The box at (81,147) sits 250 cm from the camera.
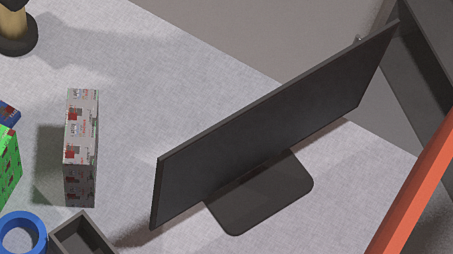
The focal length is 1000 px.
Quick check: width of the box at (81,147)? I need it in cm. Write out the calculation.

Distance from the camera ≈ 250.0 cm (as stated)
Endpoints: (63, 147), (97, 149)
Apparent size = √((97 - 63)² + (149 - 147)²) = 34 px
True size = distance from the camera · apparent size / focal length = 250.0 · 34 / 1000 = 8.5 cm
